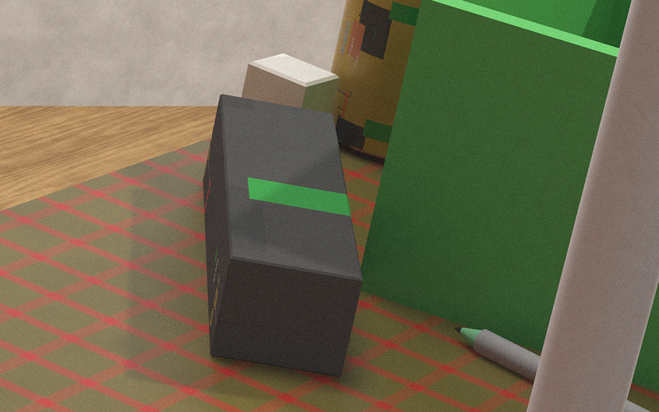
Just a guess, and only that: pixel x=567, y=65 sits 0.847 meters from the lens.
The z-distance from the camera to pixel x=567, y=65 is 1.011 meters.
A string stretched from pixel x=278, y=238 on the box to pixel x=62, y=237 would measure 0.105 meters.
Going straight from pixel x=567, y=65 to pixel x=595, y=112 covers 0.02 meters.
